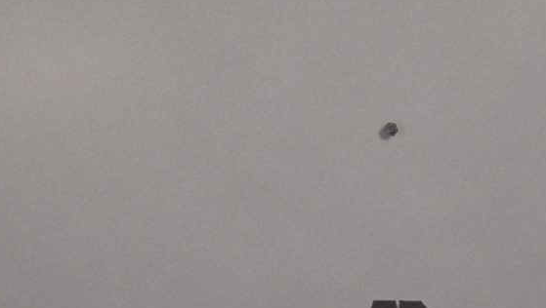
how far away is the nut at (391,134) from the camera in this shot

37.8 centimetres

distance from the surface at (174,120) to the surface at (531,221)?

28.5 centimetres

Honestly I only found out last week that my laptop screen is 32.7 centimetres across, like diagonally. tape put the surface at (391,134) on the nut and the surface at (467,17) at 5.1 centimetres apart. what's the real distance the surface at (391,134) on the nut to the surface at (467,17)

5.1 centimetres

